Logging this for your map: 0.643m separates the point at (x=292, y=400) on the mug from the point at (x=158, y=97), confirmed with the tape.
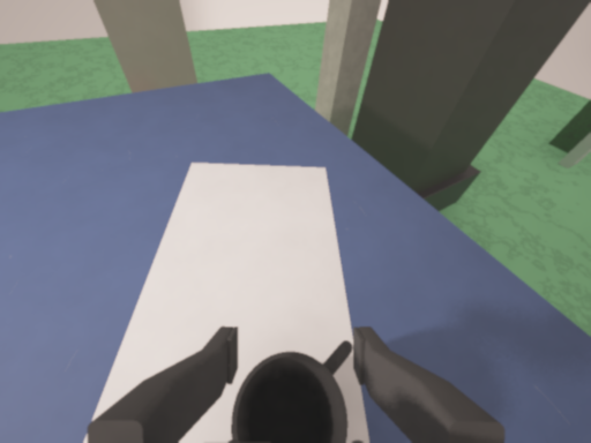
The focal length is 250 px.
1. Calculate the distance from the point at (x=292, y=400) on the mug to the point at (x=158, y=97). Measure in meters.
0.643m
